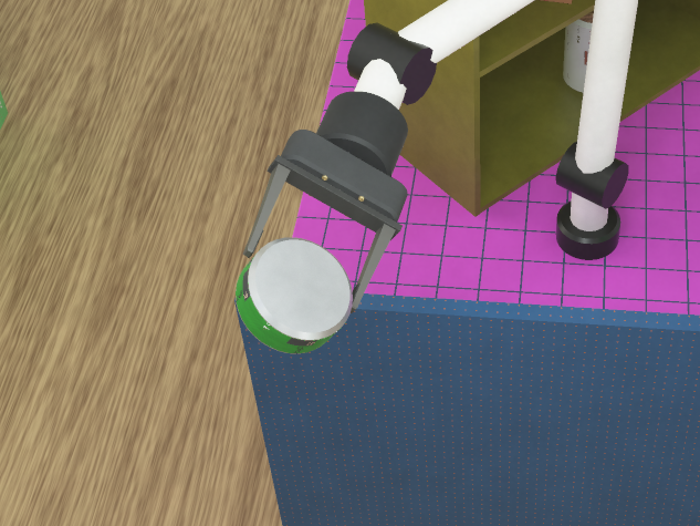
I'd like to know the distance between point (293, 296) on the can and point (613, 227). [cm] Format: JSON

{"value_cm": 56.9}

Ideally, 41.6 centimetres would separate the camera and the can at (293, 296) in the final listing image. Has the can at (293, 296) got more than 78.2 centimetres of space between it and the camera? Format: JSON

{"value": true}

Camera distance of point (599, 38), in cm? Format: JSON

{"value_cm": 129.1}

